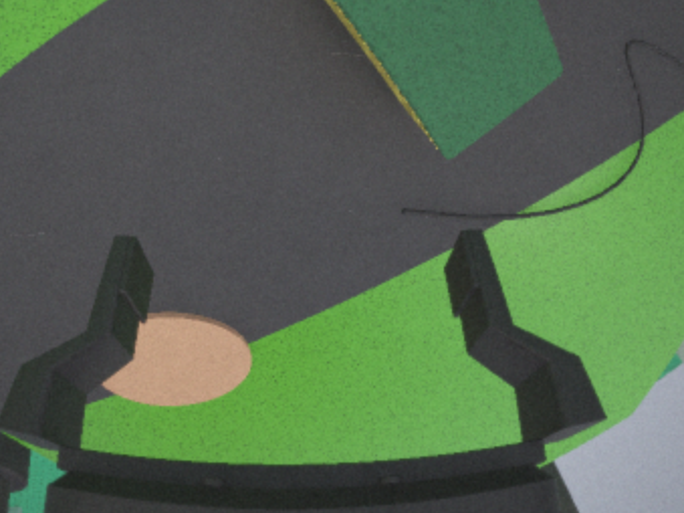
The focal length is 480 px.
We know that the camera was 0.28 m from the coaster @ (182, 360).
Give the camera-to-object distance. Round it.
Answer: 0.28 m, going by the figure you gave.
